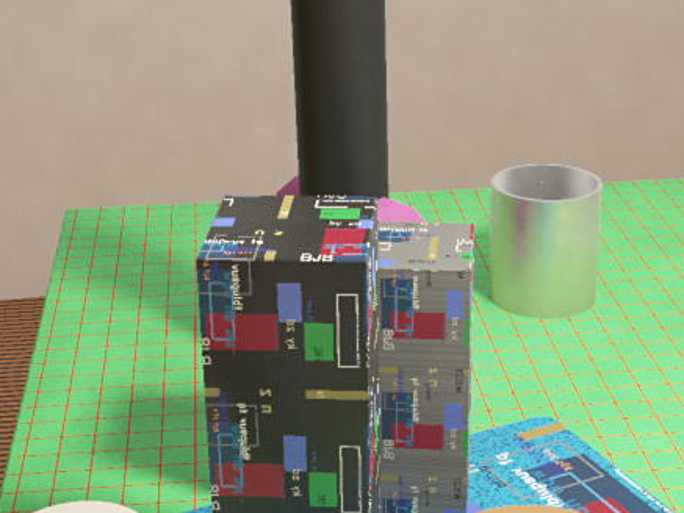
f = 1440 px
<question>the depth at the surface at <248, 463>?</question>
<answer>About 651 millimeters.</answer>
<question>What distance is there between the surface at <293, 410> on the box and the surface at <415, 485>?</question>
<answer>About 173 millimeters.</answer>
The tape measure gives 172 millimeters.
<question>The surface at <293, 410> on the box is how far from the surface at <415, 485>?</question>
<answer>172 millimeters.</answer>
